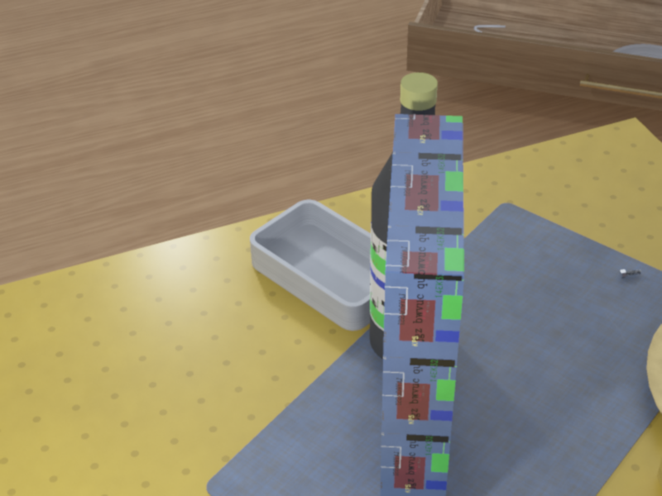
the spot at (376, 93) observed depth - 258.7 centimeters
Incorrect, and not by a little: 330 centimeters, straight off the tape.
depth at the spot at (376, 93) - 330 centimeters
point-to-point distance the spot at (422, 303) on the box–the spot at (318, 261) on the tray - 55.7 centimeters
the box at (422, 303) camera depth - 104.2 centimeters
